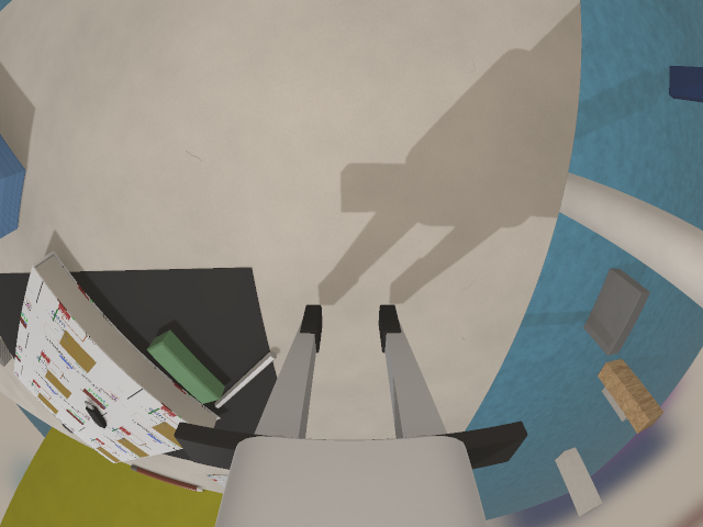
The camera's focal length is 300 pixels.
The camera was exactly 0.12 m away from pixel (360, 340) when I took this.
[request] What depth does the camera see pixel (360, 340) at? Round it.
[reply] 0.12 m
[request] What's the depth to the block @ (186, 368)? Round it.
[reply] 0.11 m
